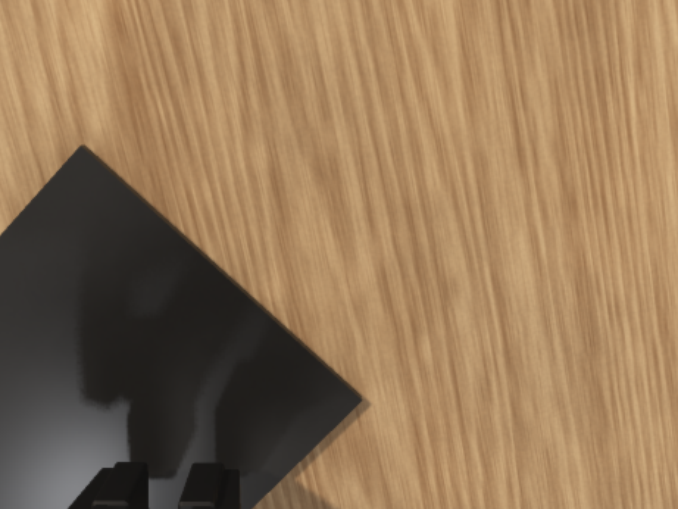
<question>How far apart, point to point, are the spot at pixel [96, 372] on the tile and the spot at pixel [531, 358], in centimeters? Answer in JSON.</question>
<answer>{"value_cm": 9.1}</answer>
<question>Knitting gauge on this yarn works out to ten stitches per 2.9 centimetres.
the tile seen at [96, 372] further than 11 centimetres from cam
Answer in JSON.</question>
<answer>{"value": true}</answer>
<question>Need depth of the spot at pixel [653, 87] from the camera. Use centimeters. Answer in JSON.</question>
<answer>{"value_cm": 14.6}</answer>
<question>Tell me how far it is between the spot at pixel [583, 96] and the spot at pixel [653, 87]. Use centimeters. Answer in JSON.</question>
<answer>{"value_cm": 1.4}</answer>
